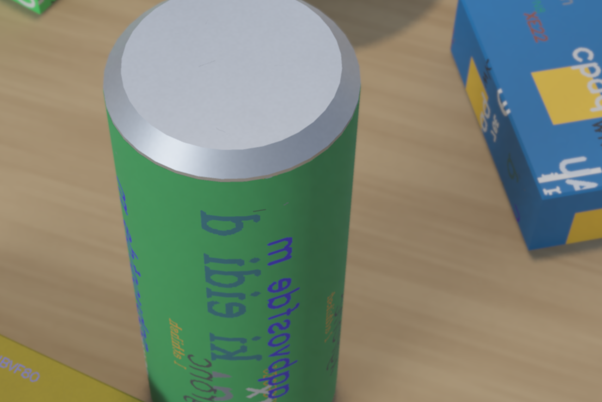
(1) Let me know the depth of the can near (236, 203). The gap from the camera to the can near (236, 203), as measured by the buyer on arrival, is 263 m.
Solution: I think there's been a mix-up: it looks like 263 mm, not 263 m.
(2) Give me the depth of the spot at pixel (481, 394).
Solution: 376 mm
